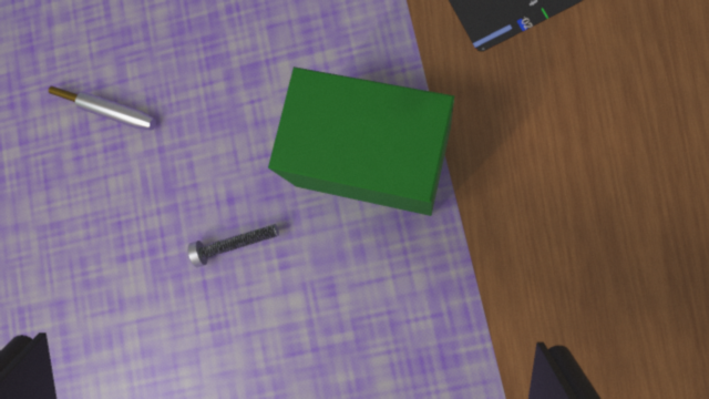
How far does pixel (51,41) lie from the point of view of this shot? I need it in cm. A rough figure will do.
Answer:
28
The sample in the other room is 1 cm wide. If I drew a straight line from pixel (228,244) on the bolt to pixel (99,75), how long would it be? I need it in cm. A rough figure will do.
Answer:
11
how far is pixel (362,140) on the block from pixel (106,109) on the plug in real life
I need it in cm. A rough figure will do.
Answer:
13
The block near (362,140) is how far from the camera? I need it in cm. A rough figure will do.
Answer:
21
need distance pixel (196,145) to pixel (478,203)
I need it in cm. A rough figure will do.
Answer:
13
